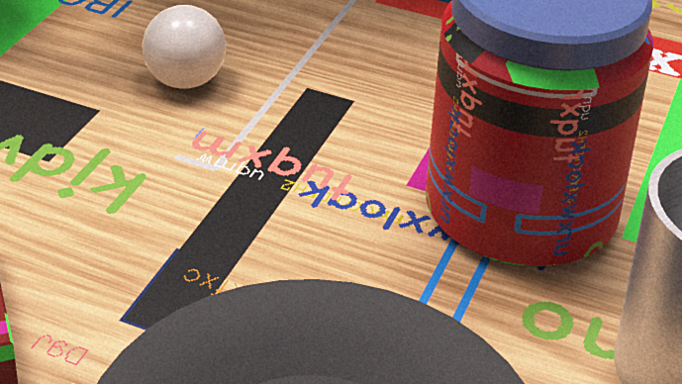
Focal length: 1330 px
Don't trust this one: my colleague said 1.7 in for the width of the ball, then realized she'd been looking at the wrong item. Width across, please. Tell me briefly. In reality, the ball is 1.5 in wide.
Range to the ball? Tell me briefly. Along the camera's viewing axis, the ball is 24.2 in out.
